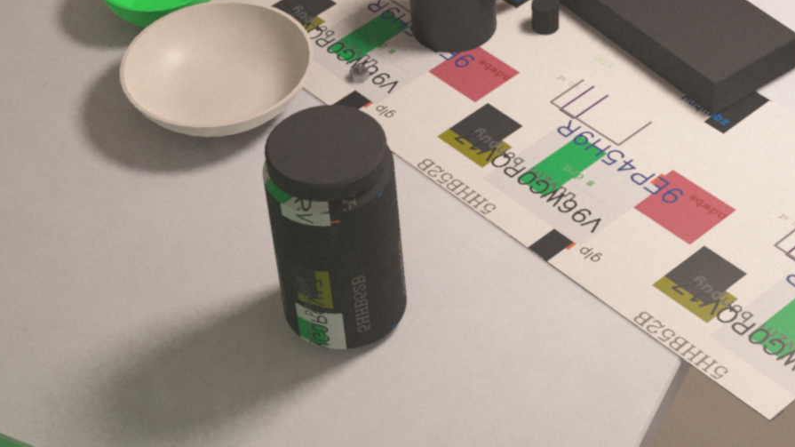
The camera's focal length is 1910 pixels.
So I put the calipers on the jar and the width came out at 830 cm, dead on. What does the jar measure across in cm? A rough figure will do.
I think there's been a mix-up: it looks like 8 cm, not 830 cm.

